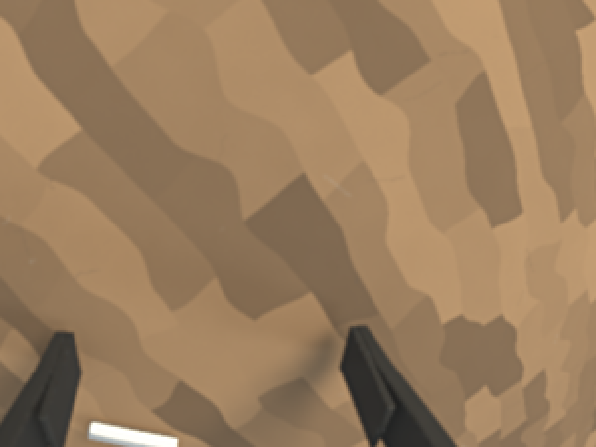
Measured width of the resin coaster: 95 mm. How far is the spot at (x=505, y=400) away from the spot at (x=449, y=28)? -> The 3D distance between the spot at (x=505, y=400) and the spot at (x=449, y=28) comes to 183 mm.
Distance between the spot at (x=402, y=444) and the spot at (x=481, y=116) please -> The Euclidean distance from the spot at (x=402, y=444) to the spot at (x=481, y=116) measures 98 mm.
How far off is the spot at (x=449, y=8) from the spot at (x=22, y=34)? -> The distance from the spot at (x=22, y=34) to the spot at (x=449, y=8) is 114 mm.
